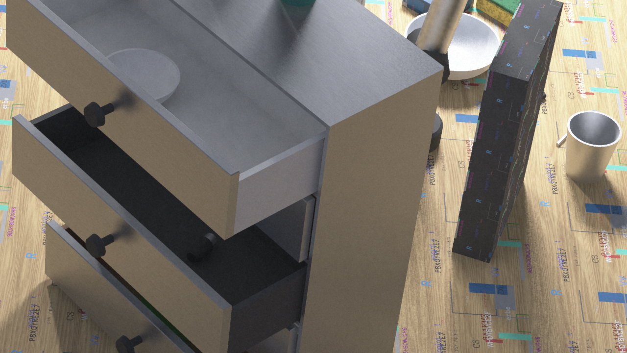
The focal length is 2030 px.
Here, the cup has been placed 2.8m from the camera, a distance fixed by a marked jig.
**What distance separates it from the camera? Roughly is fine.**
2.8m.

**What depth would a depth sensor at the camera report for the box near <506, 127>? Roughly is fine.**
Approximately 2.6m.

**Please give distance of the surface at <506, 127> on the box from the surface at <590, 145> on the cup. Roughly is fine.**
Approximately 0.3m.

